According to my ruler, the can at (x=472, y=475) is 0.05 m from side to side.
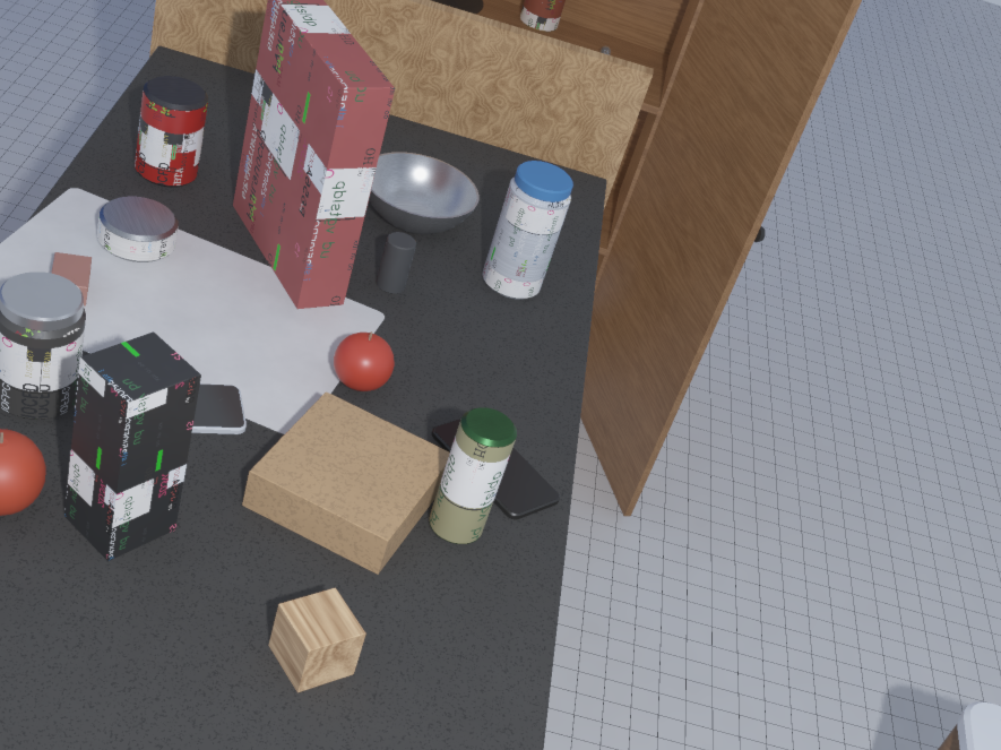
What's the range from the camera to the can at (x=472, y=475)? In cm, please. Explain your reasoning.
Real span ≈ 5.0 cm, as given
Opposite edges: (446, 467), (499, 484)
Span in the image = √((499 - 446)² + (484 - 467)²) = 56 px
Focal length ≈ 1420 px
Depth = focal length · real span / span in the image = 1420 · 5.0 / 56 = 126.8 cm
